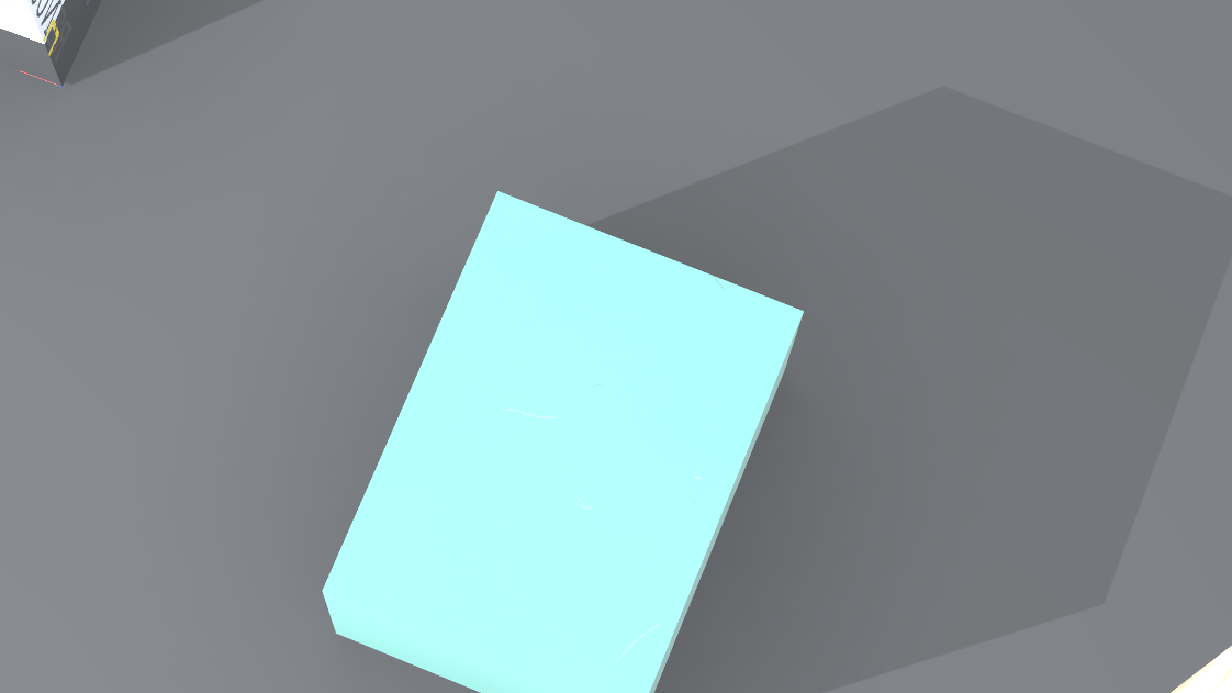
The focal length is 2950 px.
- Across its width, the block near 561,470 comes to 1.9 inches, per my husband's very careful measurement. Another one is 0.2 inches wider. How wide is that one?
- 2.1 inches
